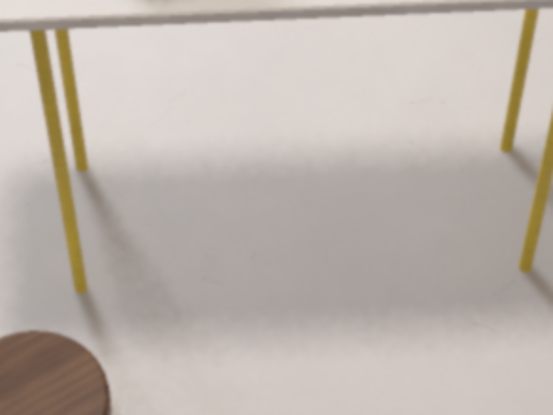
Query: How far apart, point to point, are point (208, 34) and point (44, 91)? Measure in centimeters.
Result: approx 25.2cm
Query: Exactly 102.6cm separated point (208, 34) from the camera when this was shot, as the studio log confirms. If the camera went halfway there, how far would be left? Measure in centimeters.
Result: It works out to 51.3cm.
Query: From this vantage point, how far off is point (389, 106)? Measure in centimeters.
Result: 99.9cm from the camera.
